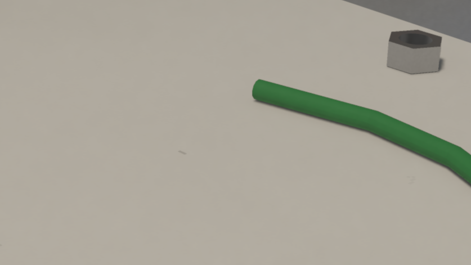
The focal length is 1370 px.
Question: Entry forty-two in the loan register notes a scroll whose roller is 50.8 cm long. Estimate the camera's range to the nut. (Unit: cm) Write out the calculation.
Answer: Actual size ~ 1.3 cm
Endpoints: (387, 49), (440, 54)
Size in pixels = sqrt((440 - 387)**2 + (54 - 49)**2) = 53 px
Distance = focal length * actual size / size in pixels = 1370 * 1.3 / 53 = 33.6 cm
